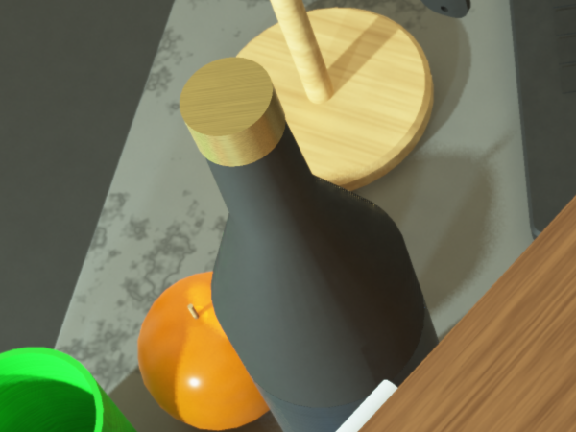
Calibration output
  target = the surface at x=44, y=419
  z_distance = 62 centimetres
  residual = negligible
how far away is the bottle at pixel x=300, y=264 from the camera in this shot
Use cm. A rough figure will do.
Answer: approximately 44 centimetres
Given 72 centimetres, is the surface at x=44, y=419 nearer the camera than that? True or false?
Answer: true
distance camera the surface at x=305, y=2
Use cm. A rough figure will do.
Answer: approximately 74 centimetres
